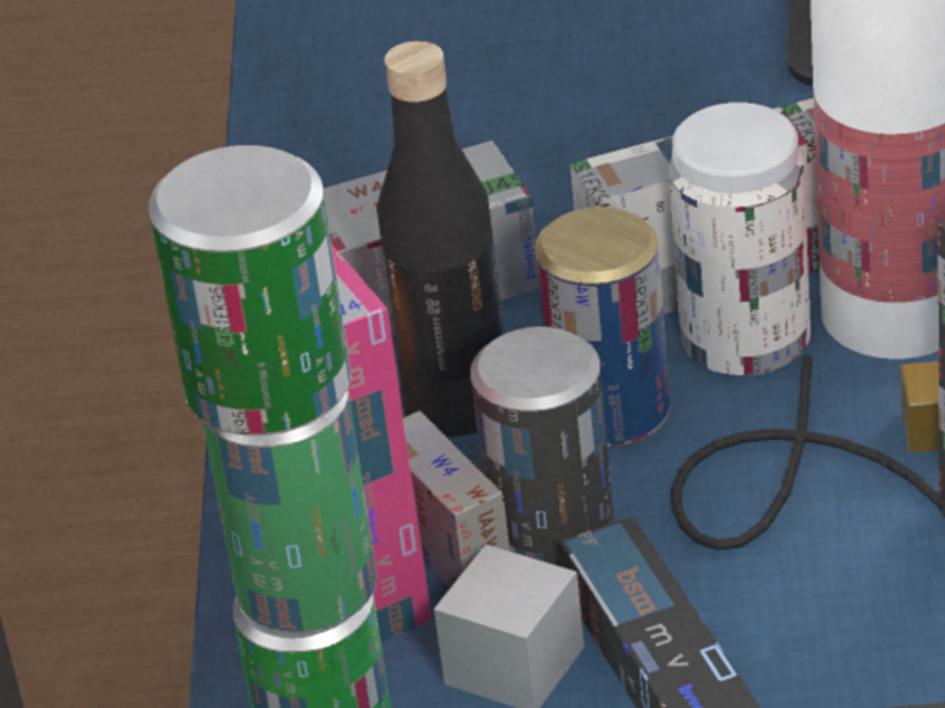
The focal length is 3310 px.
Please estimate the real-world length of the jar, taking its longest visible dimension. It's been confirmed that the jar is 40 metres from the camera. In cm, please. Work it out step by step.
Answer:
40 metres can't be right, so I'll go by the picture.
Depth ≈ 183.4 cm
Edges: (732, 104), (750, 375)
Size in the image = √((750 − 732)² + (375 − 104)²) = 272 px
Physical size = depth × size in the image ÷ focal length = 183.4 × 272 ÷ 3310 = 15.1 cm
